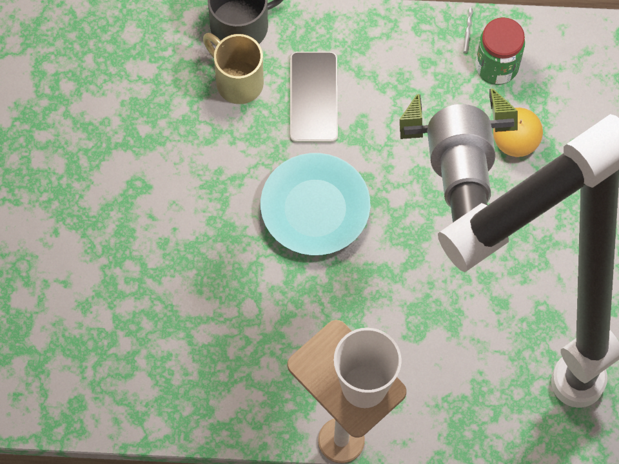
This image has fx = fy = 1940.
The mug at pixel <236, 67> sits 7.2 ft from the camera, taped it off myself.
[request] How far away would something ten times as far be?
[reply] 72 ft
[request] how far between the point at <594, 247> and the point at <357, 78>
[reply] 1.7 ft
